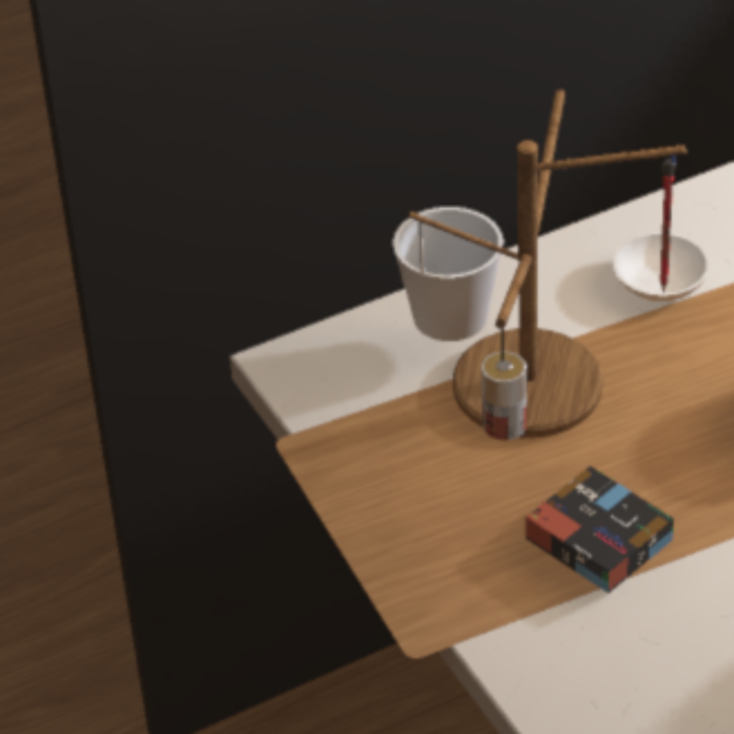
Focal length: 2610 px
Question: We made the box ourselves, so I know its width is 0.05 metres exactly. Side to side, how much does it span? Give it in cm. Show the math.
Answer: Physical span = 5.0 cm (as stated)
So the width is 5.0 cm.
